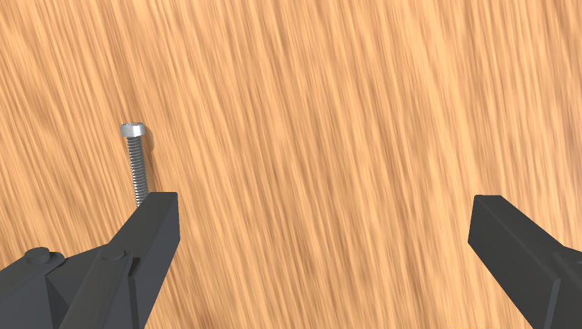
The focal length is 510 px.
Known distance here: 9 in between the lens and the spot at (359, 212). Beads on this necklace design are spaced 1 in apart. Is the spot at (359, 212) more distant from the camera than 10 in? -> no
